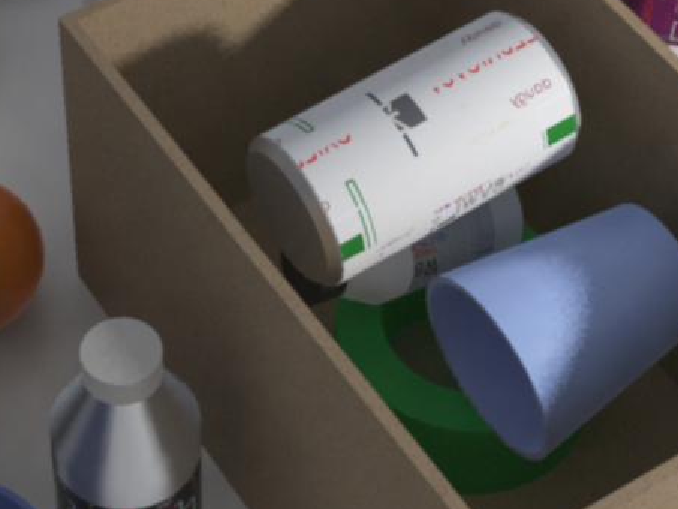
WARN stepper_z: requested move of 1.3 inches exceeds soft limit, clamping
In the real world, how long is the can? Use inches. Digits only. 5.2
